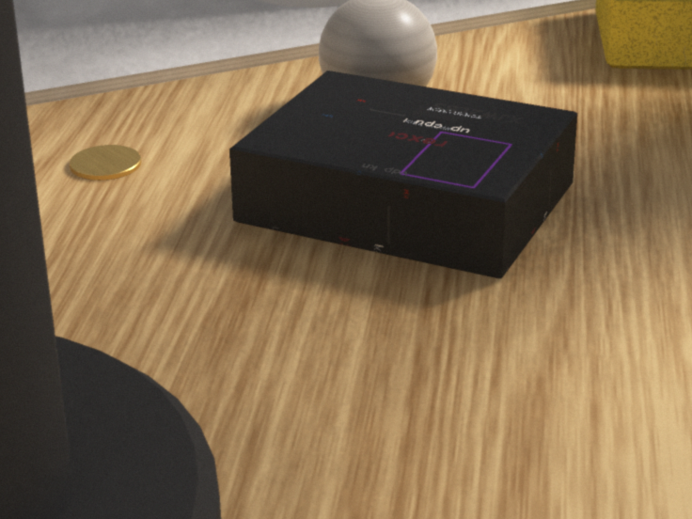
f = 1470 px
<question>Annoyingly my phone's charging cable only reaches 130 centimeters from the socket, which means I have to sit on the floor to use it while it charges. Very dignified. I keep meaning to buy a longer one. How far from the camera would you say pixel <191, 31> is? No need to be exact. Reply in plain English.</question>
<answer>The distance from the camera to pixel <191, 31> is 59 centimeters.</answer>
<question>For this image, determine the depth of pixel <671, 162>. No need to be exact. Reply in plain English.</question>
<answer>The camera is separated from pixel <671, 162> by 50 centimeters.</answer>
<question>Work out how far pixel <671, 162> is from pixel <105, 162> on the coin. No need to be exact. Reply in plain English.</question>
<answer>Straight-line distance, pixel <105, 162> on the coin to pixel <671, 162>: 19 centimeters.</answer>
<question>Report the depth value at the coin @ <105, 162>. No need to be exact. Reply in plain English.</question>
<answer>The range from the camera to the coin @ <105, 162> is 50 centimeters.</answer>
